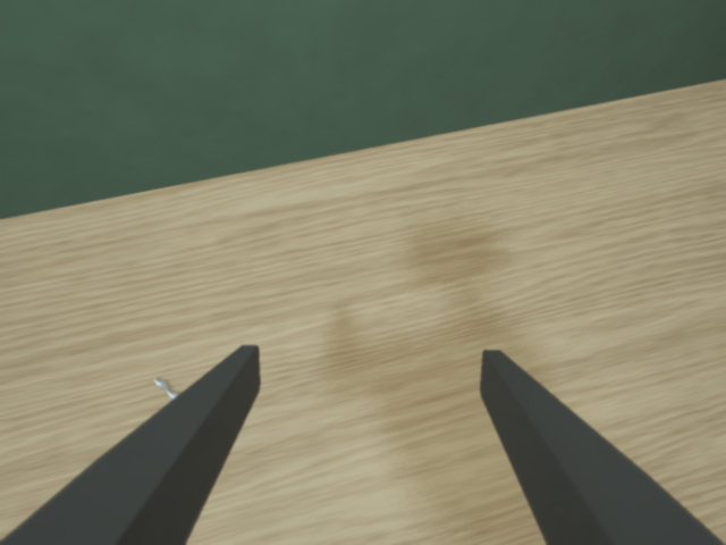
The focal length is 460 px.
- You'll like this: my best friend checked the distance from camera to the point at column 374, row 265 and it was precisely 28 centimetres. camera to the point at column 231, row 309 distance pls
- approx. 26.5 centimetres
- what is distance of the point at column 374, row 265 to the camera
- 28 centimetres
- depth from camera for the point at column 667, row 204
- approx. 30.4 centimetres
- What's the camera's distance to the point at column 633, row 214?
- approx. 30 centimetres
